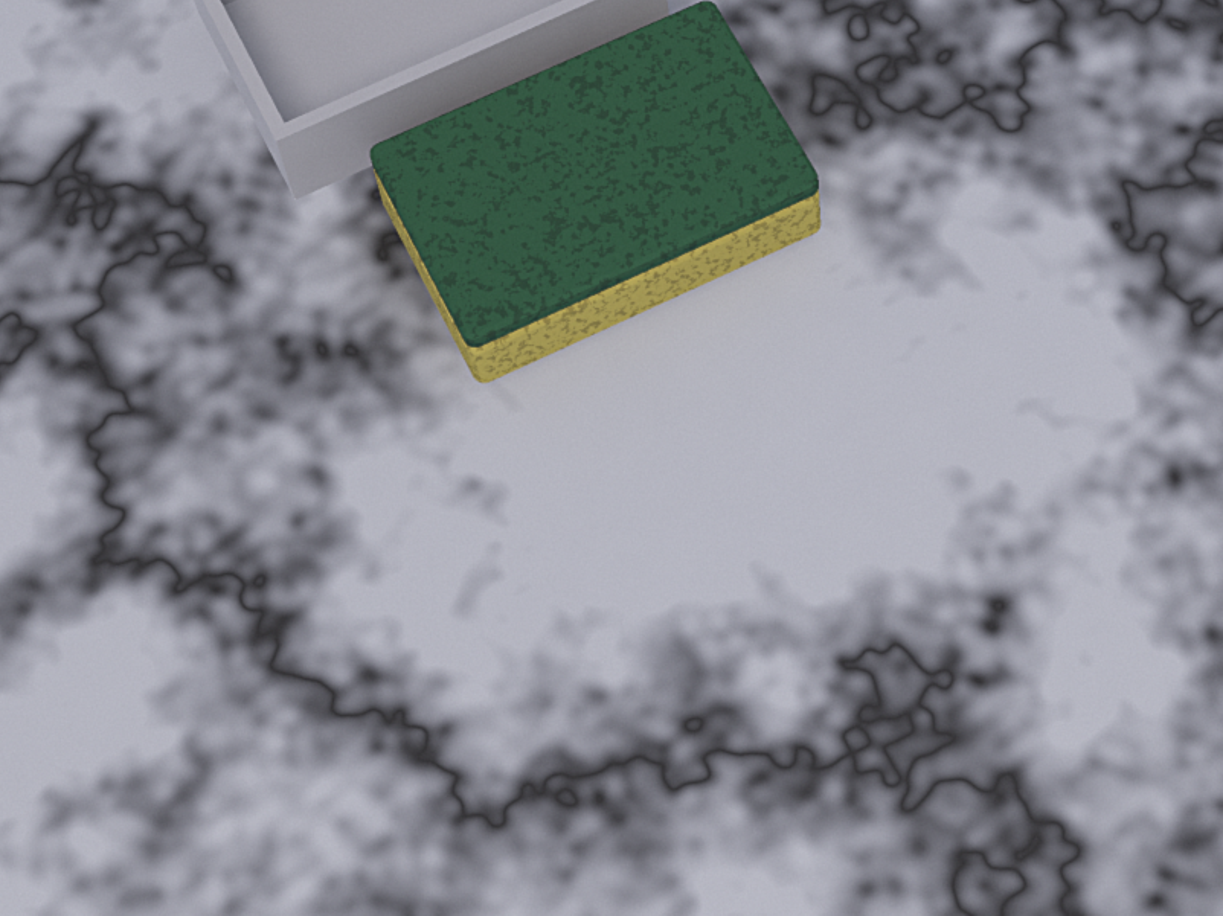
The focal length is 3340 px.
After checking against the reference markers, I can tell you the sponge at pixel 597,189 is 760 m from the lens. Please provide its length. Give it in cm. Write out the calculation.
760 m can't be right, so I'll go by the picture.
Depth ≈ 76.0 cm
Opposite edges: (418, 269), (775, 106)
Apparent size = √((775 - 418)² + (269 - 106)²) = 392 px
Actual size = depth × apparent size / focal length = 76.0 × 392 / 3340 = 8.9 cm
